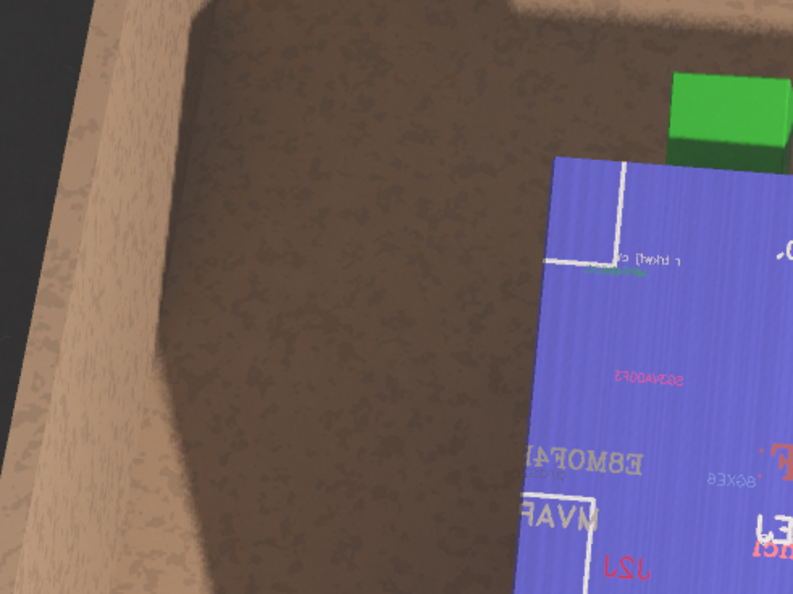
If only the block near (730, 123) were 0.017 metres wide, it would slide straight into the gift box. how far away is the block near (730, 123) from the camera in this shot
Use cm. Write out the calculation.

Actual size ≈ 3.0 cm
Endpoints: (670, 118), (792, 127)
Size in the image = sqrt((792 - 670)^2 + (127 - 118)^2) = 122 px
Focal length ≈ 4700 px
Distance = focal length * actual size / size in the image = 4700 * 3.0 / 122 = 115.6 cm
